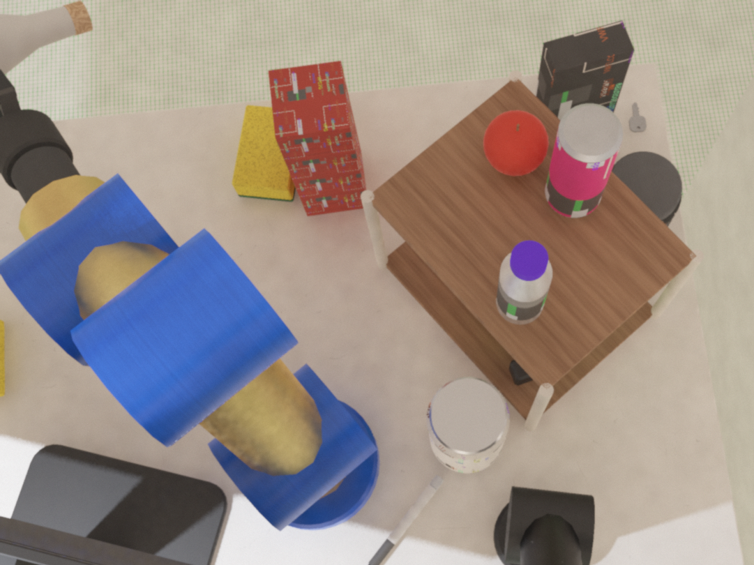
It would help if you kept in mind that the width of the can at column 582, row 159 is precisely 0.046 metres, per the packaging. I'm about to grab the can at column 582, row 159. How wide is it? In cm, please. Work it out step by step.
Real span = 4.6 cm (given)
So the width is 4.6 cm.
